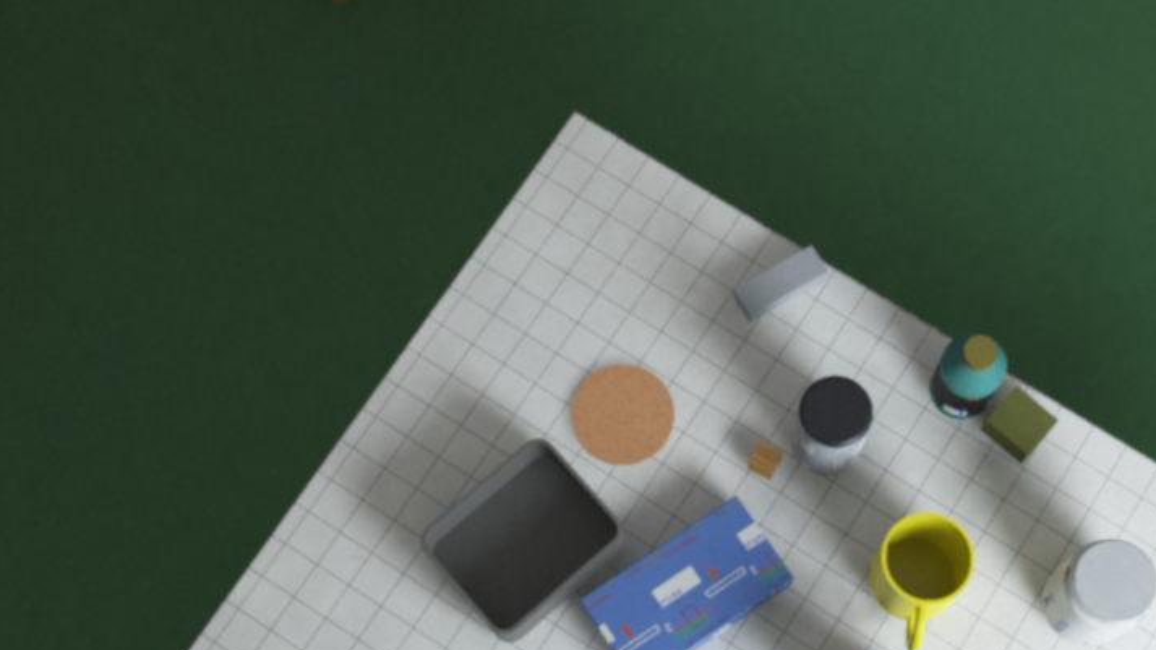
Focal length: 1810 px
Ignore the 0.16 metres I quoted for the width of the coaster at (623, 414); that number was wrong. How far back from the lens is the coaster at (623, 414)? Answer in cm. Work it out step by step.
Real span ≈ 9.6 cm
Edges: (571, 414), (673, 414)
Span in pixels = 673 - 571 = 102 px
Depth = focal length · real span / span in pixels = 1810 · 9.6 / 102 = 170.4 cm
